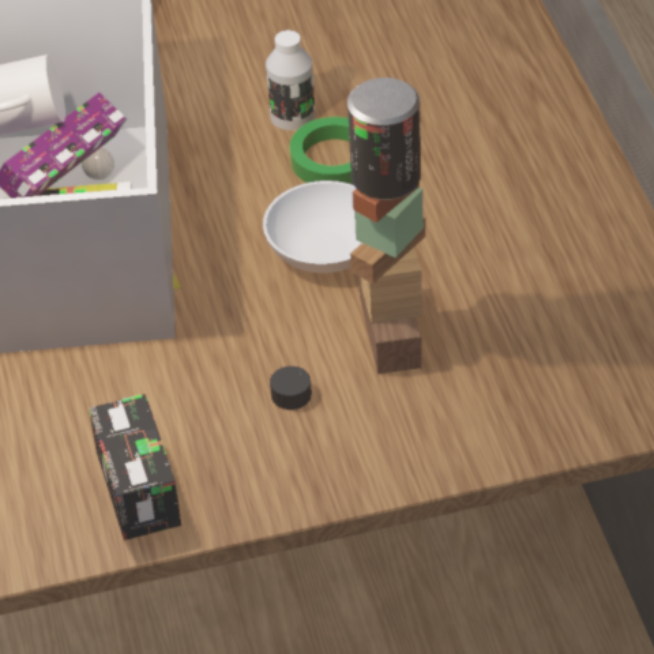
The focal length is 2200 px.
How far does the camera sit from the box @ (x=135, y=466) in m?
2.26 m
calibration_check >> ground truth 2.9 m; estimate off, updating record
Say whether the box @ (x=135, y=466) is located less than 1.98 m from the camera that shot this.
No
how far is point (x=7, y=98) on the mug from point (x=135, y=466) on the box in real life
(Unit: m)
0.67 m
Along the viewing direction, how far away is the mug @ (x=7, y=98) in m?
3.26 m
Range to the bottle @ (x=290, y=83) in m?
3.45 m
